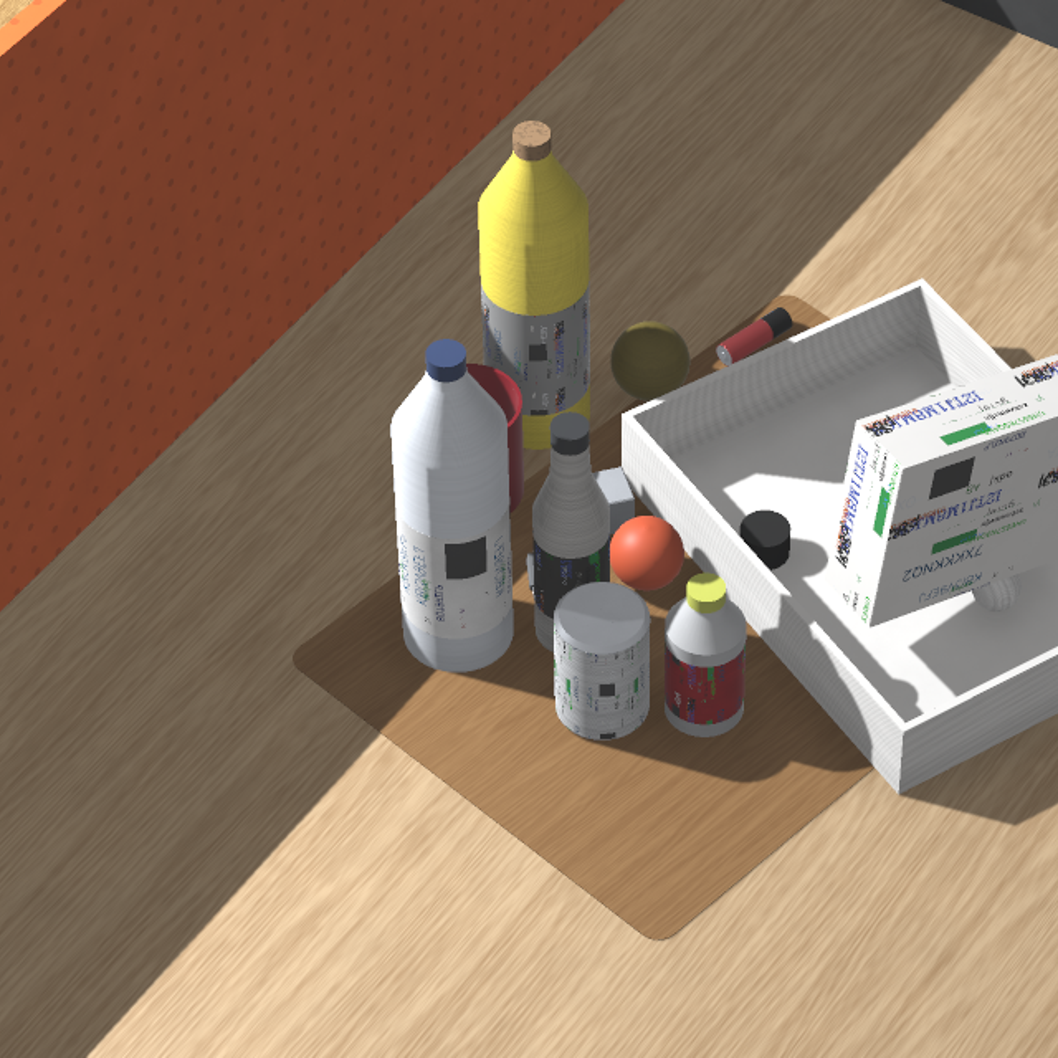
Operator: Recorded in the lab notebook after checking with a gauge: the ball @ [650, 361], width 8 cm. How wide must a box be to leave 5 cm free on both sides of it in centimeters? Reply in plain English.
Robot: It works out to 18 cm.
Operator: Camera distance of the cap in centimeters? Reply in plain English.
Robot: Measured from the camera, the cap is 400 cm away.
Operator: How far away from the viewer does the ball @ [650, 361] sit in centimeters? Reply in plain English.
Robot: The camera is separated from the ball @ [650, 361] by 412 cm.
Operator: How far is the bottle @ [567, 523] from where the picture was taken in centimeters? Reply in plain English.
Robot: Measured from the camera, the bottle @ [567, 523] is 381 cm away.
